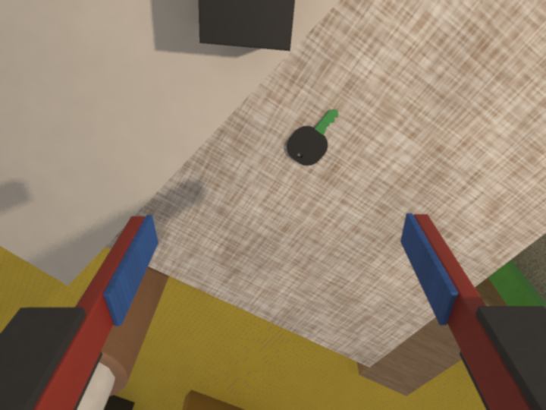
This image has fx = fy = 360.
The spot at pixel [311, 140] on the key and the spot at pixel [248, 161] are 0.049 m apart.
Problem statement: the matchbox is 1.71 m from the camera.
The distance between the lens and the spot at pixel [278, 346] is 1.764 m.
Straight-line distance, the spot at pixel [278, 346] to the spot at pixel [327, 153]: 1.666 m.
